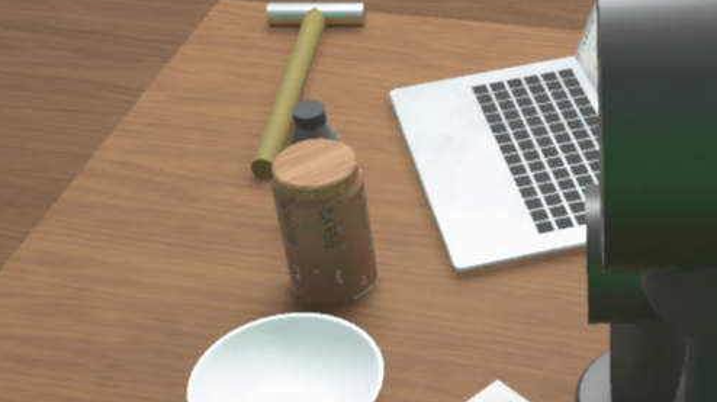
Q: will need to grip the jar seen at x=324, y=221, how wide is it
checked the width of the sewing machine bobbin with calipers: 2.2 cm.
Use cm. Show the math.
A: Depth ≈ 119.0 cm
Edges: (280, 230), (368, 213)
Apparent size = √((368 − 280)² + (230 − 213)²) = 90 px
Focal length ≈ 1390 px
True size = depth × apparent size / focal length = 119.0 × 90 / 1390 = 7.7 cm
